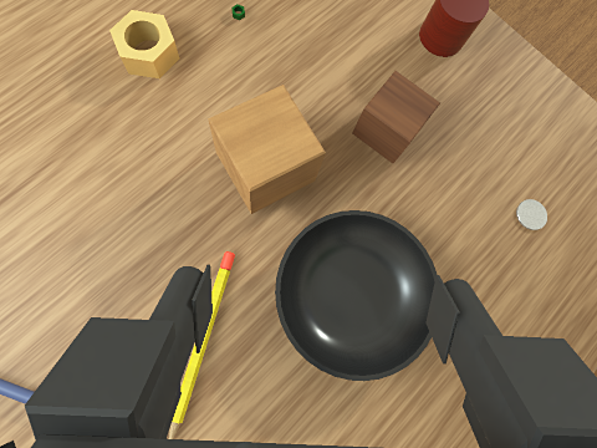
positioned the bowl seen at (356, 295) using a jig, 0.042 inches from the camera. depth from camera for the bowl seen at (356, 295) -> 0.042 inches can't be right. It looks like about 10.8 inches.
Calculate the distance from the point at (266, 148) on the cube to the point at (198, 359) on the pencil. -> 5.3 inches
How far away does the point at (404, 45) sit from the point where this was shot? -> 13 inches
